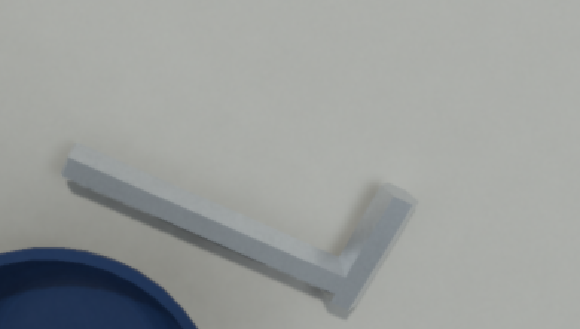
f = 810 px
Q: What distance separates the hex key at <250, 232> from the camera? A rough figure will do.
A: ~0.19 meters.
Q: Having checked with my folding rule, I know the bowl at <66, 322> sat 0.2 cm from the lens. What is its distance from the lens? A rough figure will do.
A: That 0.2 cm doesn't fit this picture. I'd estimate 0.2 meters.
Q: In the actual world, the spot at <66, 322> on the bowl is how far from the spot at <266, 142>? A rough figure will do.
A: ~0.07 meters.
